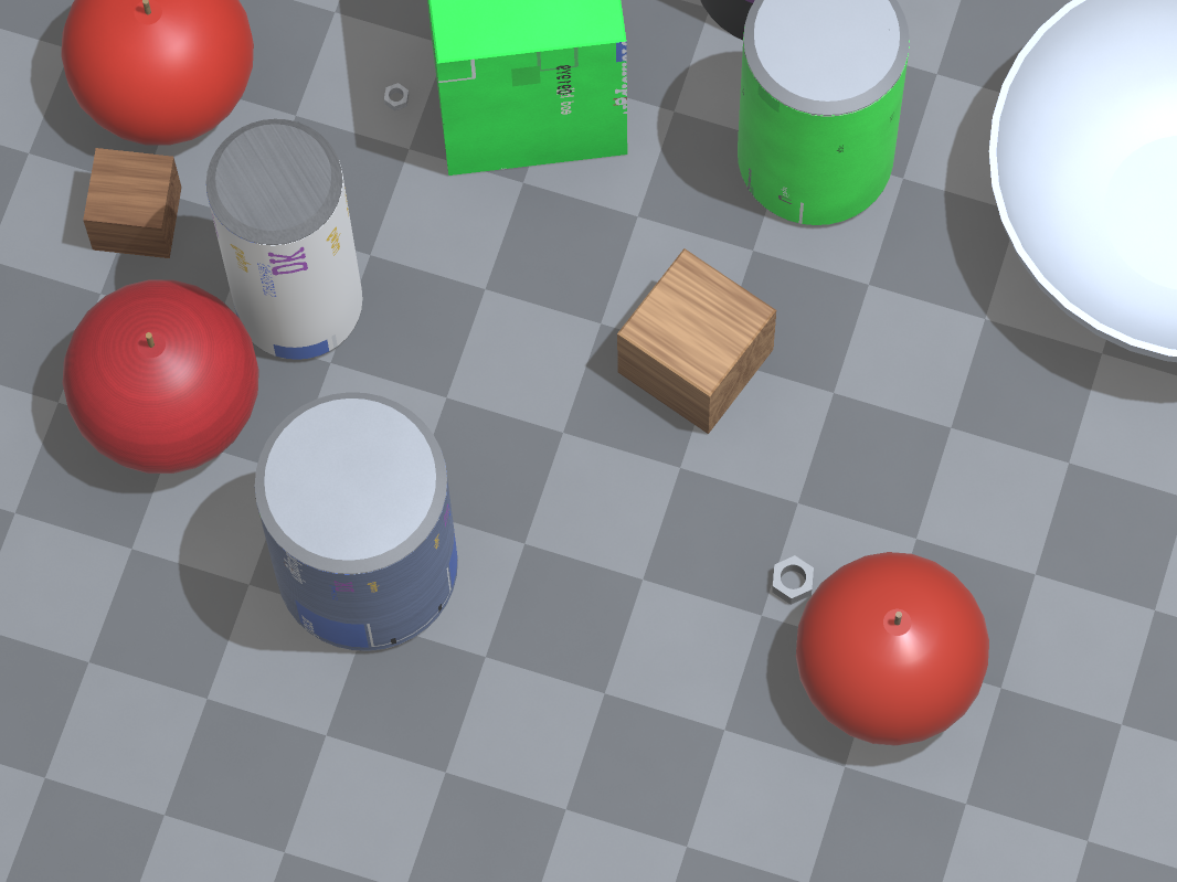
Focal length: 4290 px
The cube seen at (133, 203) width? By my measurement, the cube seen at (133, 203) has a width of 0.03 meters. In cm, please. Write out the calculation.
Actual size = 3.0 cm (from the question)
No estimate is needed, so the answer is 3.0 cm.
